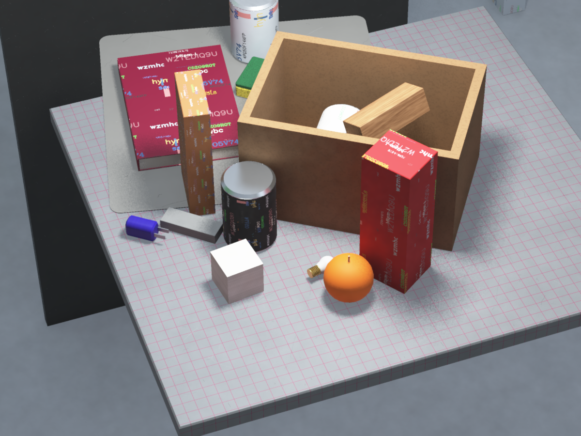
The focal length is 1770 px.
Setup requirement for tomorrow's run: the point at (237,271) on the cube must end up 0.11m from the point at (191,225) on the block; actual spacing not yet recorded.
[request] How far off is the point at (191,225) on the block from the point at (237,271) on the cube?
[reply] 0.15m
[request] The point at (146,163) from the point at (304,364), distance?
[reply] 0.43m
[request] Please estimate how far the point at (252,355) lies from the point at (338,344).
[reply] 0.11m
